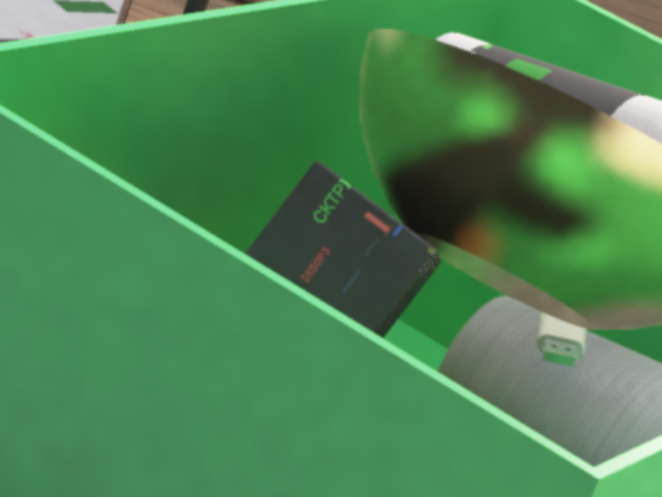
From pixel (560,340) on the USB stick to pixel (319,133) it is 0.128 meters.
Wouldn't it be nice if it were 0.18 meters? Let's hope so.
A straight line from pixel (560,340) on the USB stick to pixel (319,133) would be 0.128 meters long.
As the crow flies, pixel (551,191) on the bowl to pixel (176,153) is 0.149 meters.
